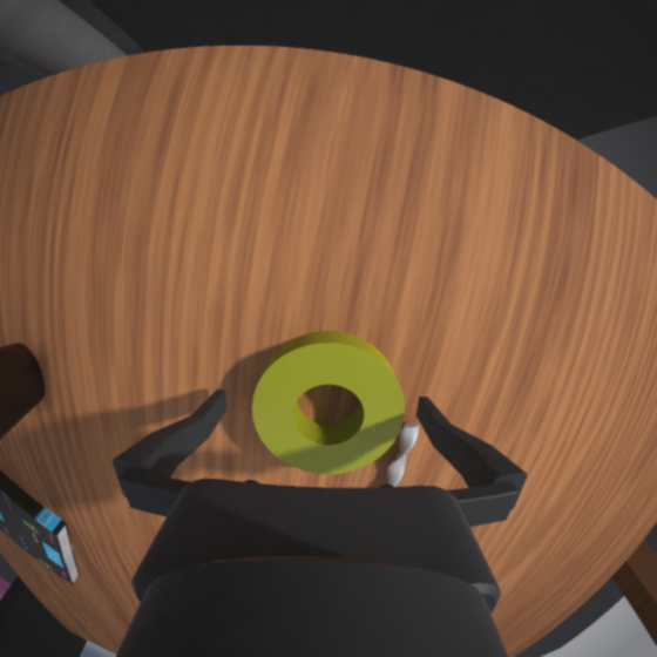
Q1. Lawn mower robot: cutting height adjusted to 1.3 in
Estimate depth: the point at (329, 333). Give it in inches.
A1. 5.6 in.

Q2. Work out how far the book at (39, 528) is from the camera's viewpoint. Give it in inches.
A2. 7.1 in.

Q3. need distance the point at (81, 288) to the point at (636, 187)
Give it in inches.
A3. 13.7 in.

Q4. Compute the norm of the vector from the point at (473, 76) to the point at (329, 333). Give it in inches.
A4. 27.3 in.

